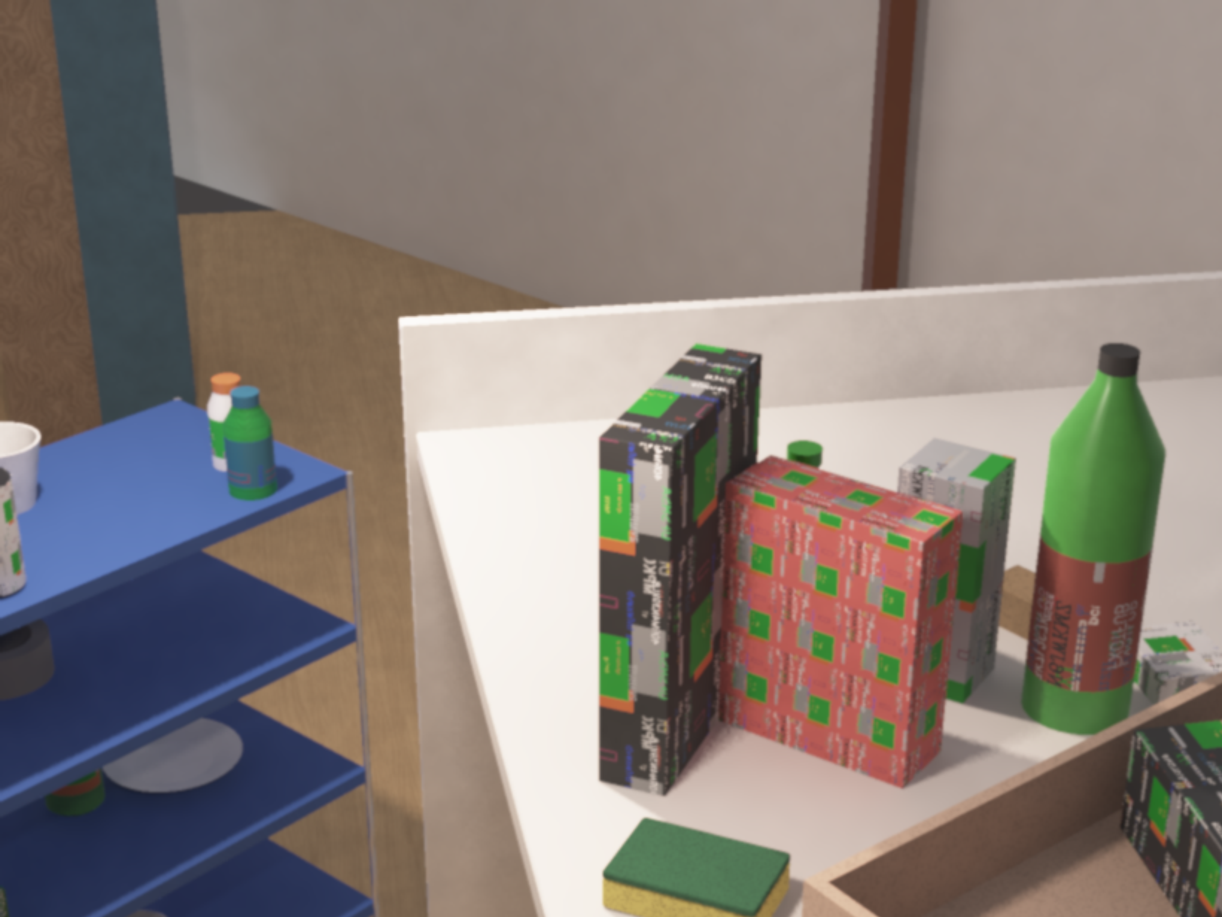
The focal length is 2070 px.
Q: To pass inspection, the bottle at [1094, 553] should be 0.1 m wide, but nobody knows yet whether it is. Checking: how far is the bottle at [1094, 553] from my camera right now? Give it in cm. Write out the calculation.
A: True span ~ 8.6 cm
Endpoints: (1040, 530), (1153, 546)
Span in the image = sqrt((1153 - 1040)**2 + (546 - 530)**2) = 114 px
Depth = focal length * true span / span in the image = 2070 * 8.6 / 114 = 156.2 cm
